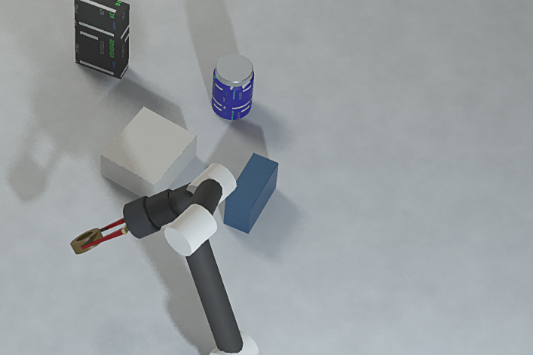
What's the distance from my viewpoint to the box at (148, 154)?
Approximately 12.2 feet.
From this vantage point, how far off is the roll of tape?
Approximately 11.4 feet.
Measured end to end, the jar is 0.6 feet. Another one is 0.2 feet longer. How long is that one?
0.8 feet.
